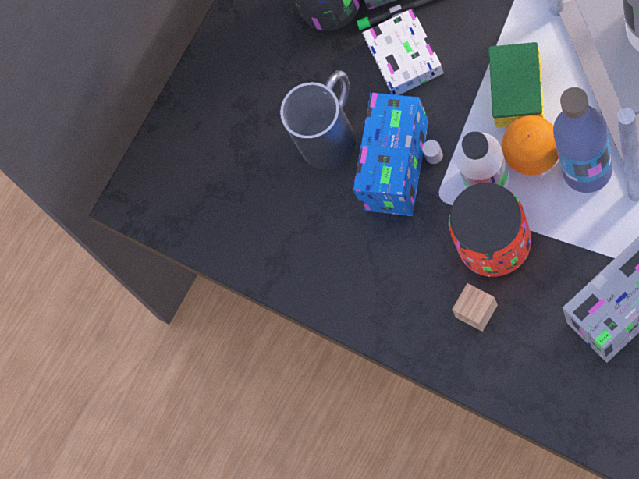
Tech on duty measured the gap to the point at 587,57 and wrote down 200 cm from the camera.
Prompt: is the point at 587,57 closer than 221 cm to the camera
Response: Yes

